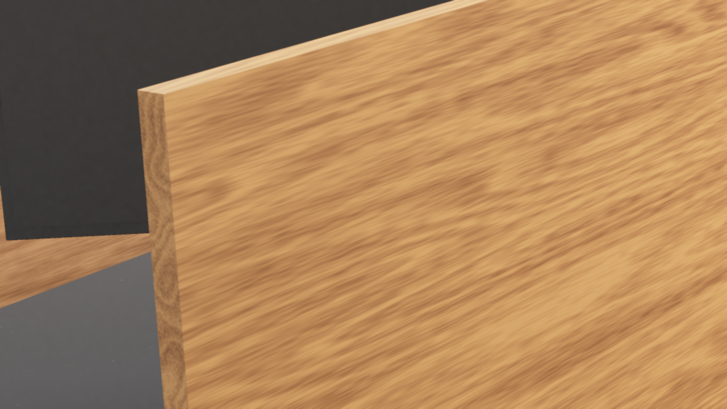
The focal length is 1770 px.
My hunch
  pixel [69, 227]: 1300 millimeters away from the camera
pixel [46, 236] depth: 1558 millimeters
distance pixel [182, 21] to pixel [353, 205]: 481 millimeters
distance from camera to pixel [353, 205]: 1077 millimeters
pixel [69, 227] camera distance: 1557 millimeters
